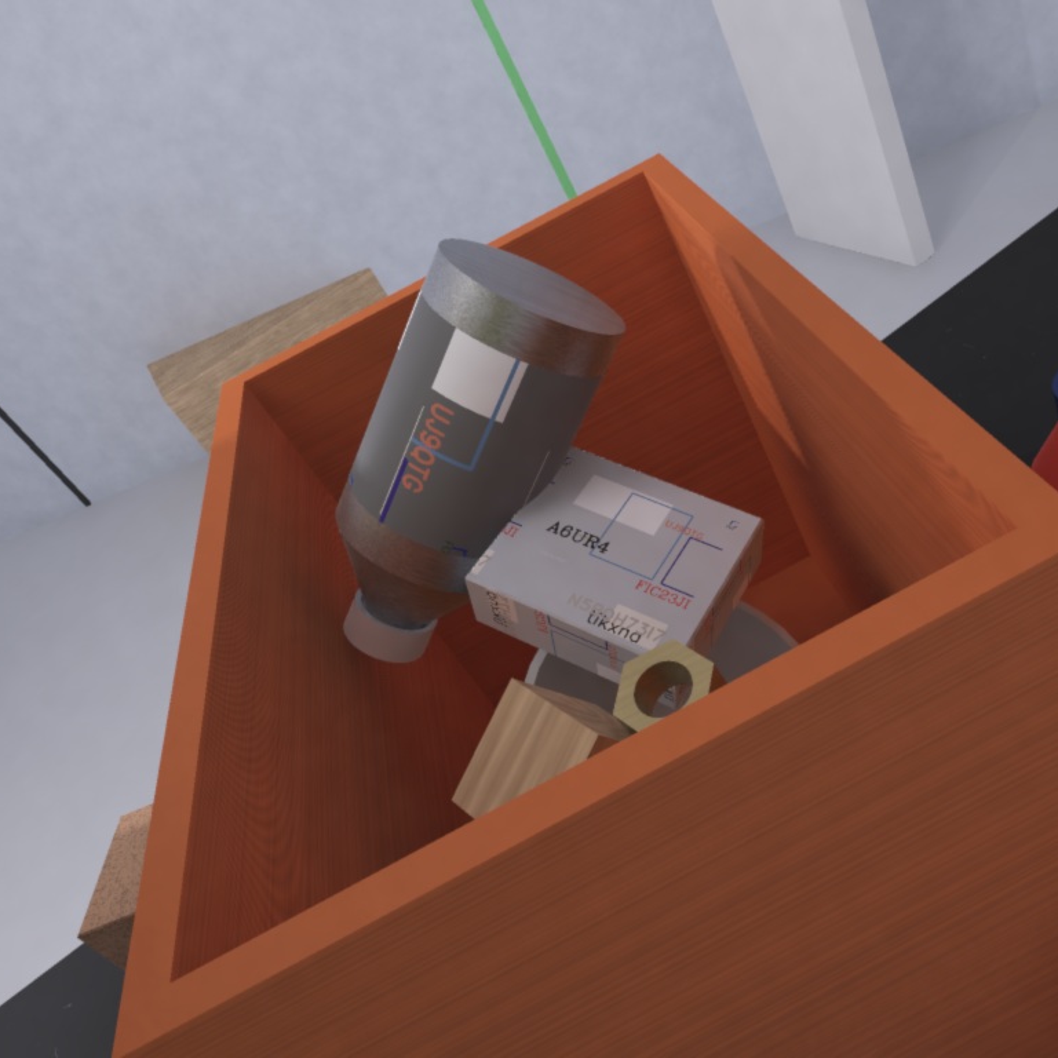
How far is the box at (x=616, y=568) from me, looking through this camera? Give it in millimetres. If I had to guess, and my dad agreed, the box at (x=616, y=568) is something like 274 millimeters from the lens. The camera sees the box at (x=616, y=568) at a depth of 332 millimeters.
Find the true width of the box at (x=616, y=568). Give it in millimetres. The box at (x=616, y=568) measures 76 millimeters across.
